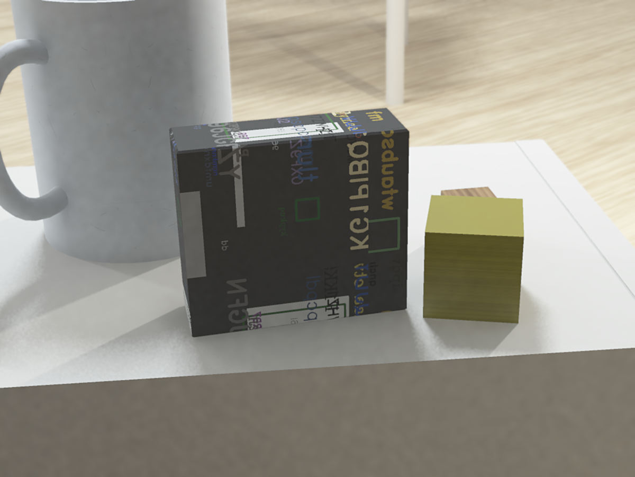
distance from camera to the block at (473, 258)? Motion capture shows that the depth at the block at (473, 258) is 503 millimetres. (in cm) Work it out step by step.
Depth ≈ 50.3 cm, as given
No estimate is needed, so the answer is 50.3 cm.
